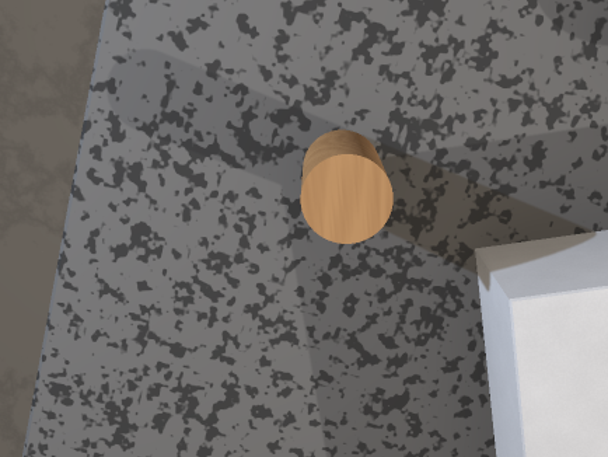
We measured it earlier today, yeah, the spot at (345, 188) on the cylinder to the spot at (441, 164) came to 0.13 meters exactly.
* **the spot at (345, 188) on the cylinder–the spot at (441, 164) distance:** 0.13 meters
